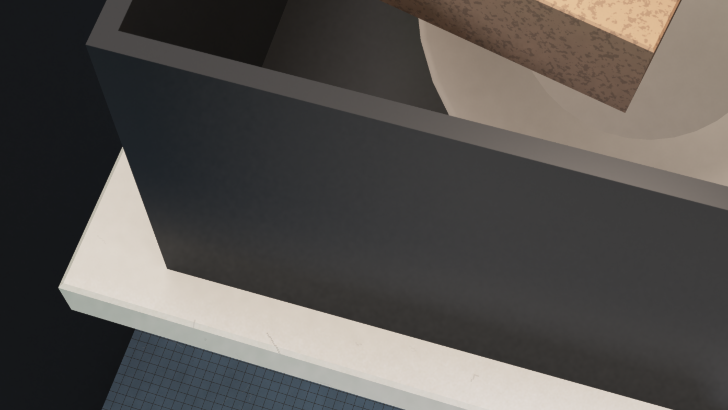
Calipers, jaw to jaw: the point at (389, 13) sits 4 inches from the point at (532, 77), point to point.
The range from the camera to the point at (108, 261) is 19 inches.
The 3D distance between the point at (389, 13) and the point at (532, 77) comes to 4 inches.
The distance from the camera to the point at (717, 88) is 18 inches.
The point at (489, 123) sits 17 inches from the camera.
